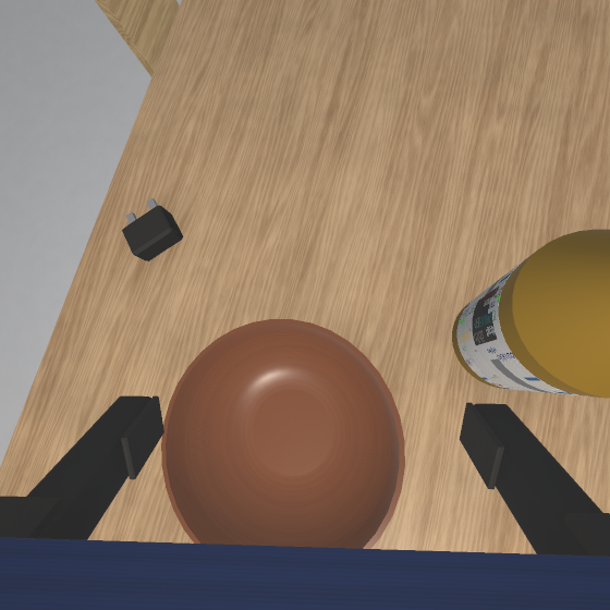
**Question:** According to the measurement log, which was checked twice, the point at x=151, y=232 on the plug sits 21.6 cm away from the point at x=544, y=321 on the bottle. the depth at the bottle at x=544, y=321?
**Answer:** ~9.6 cm

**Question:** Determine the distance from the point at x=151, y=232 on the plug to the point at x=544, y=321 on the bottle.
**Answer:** 21.6 cm

